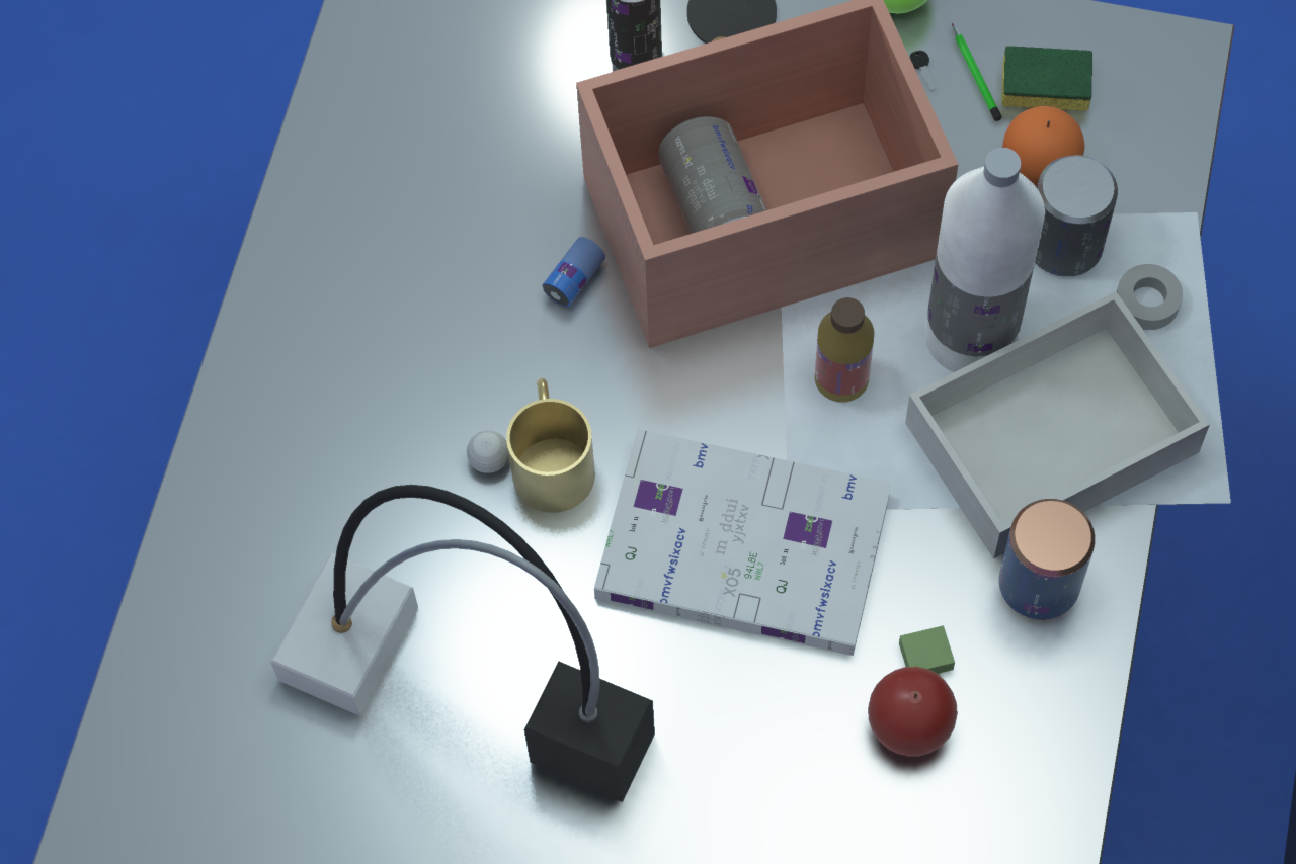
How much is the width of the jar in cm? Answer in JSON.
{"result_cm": 8}
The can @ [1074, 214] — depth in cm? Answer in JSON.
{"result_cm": 247}
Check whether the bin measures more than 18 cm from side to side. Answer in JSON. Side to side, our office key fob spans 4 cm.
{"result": true}
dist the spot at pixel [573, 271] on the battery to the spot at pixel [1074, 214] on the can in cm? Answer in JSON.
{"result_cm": 47}
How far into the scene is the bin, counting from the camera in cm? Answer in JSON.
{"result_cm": 250}
